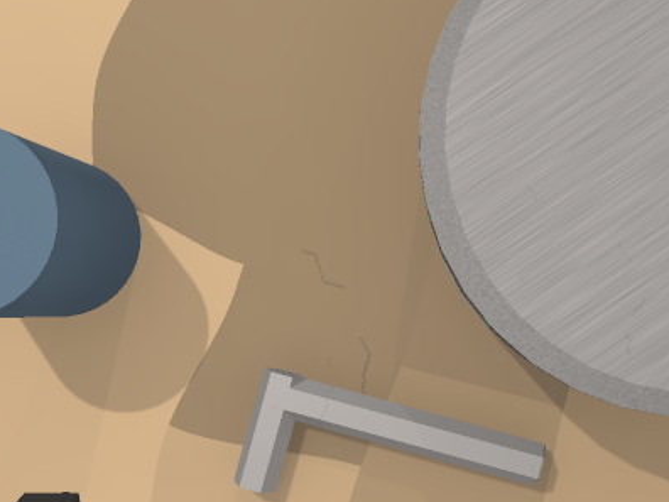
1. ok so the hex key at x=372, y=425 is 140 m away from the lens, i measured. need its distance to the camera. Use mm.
That 140 m doesn't fit this picture. I'd estimate 144 millimeters.
